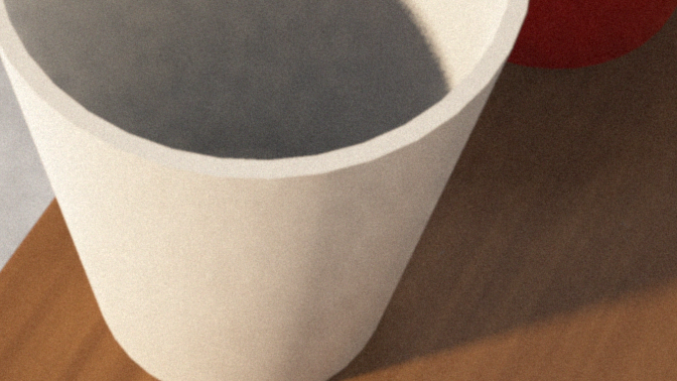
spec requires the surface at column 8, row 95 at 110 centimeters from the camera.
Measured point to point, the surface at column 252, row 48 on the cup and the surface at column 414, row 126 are 10 centimeters apart.
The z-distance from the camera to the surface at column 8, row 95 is 137 centimeters.
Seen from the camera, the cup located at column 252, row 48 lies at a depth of 34 centimeters.
